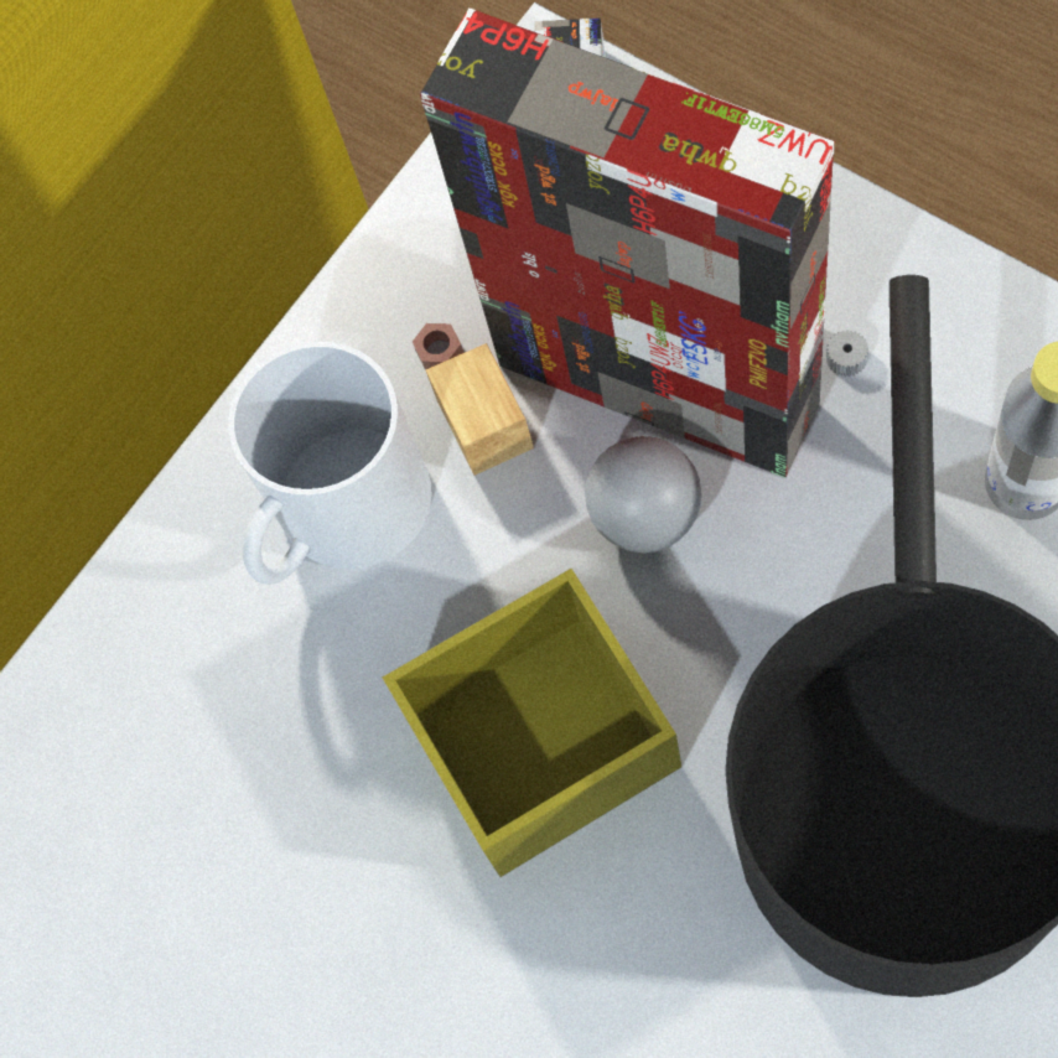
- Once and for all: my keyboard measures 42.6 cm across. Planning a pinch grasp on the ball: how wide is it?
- ~6.5 cm
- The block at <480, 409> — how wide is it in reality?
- ~4 cm
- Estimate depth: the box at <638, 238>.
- ~95.7 cm
